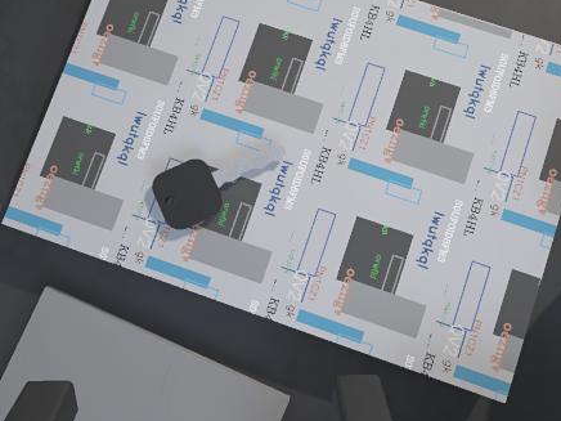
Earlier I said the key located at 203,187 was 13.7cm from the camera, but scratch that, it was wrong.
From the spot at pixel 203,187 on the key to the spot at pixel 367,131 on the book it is 6.5cm.
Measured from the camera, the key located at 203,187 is 18.9cm away.
